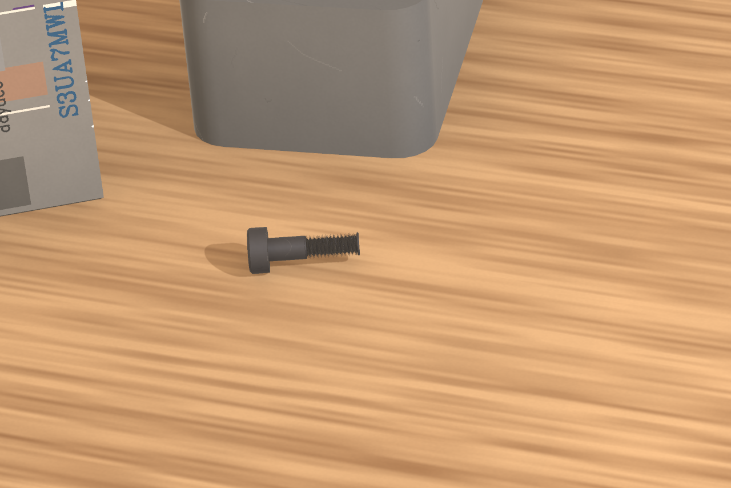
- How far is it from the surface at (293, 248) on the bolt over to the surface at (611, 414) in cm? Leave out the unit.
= 9.5
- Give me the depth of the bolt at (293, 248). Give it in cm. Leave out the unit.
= 65.4
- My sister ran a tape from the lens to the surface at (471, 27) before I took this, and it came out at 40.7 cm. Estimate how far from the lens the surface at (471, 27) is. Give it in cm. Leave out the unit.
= 40.7
